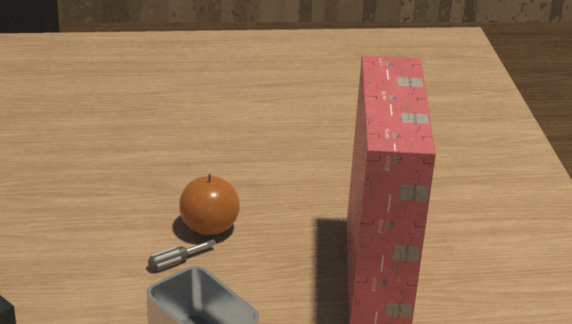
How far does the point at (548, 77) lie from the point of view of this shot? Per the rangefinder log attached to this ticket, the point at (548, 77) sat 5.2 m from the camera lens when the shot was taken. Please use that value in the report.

5.2 m

